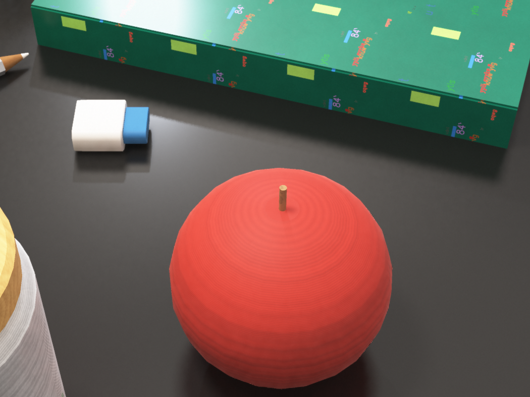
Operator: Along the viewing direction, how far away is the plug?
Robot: 45.7 cm
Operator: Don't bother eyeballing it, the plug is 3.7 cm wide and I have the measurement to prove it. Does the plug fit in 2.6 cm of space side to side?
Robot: no
